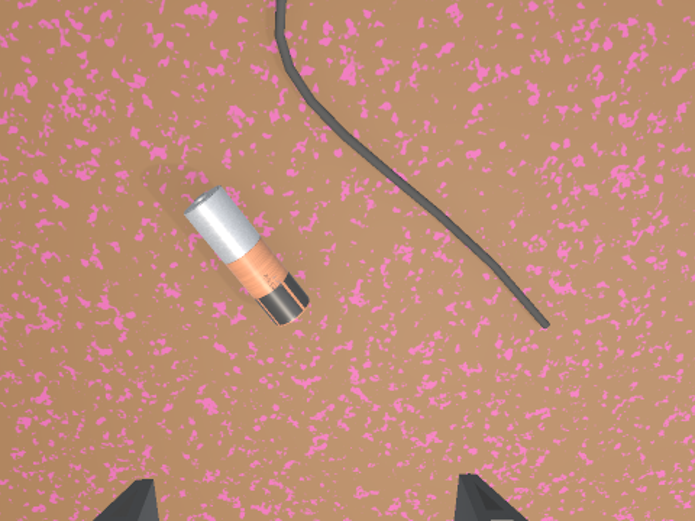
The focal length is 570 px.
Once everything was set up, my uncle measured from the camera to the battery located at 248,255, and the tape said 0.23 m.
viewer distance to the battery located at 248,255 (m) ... 0.23
